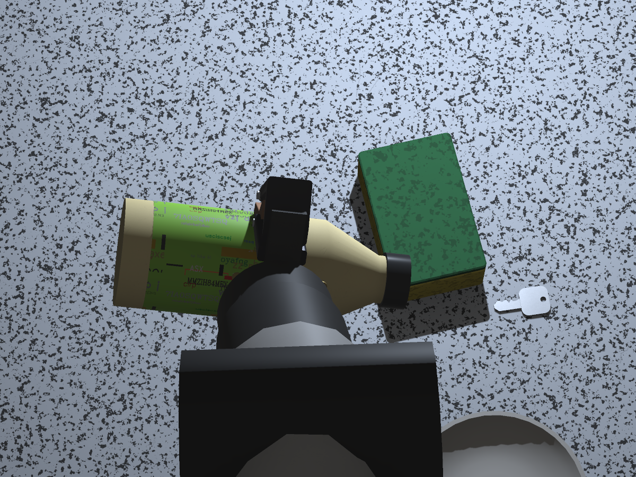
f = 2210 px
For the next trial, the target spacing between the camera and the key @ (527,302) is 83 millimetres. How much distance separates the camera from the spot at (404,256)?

Around 1193 millimetres.

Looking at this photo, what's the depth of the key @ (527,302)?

It's 1540 millimetres away.

